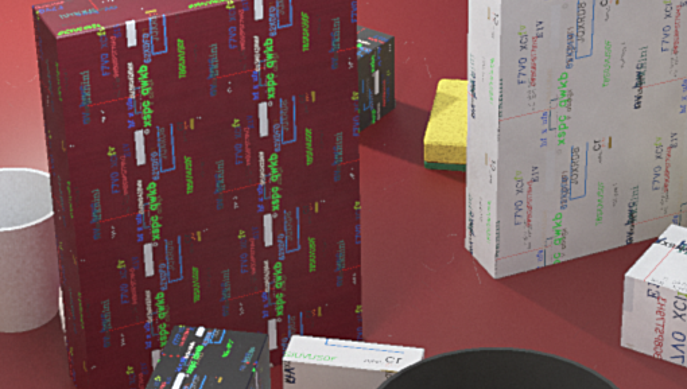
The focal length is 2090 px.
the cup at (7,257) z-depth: 4.8 feet
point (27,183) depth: 5 feet
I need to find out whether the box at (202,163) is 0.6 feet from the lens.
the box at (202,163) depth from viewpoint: 4.5 feet
